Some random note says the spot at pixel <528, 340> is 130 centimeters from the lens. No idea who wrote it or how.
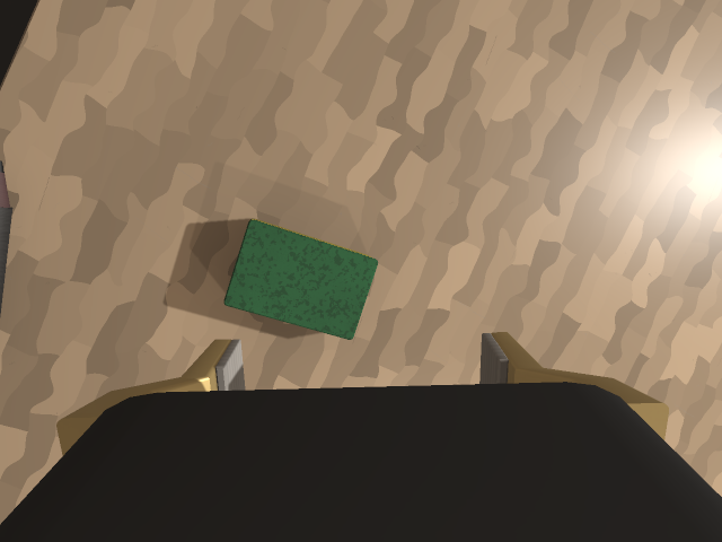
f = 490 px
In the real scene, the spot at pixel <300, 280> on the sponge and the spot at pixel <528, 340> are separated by 20.5 centimeters, point to point.
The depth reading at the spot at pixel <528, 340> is 41.7 centimeters.
